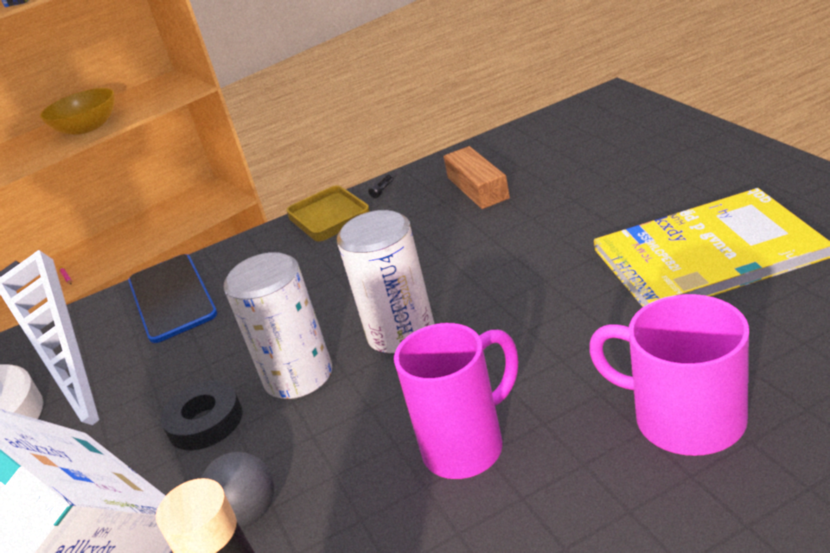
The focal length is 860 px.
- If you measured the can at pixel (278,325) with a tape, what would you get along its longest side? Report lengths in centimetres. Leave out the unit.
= 13
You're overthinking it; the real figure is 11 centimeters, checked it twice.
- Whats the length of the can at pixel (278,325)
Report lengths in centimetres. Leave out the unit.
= 11
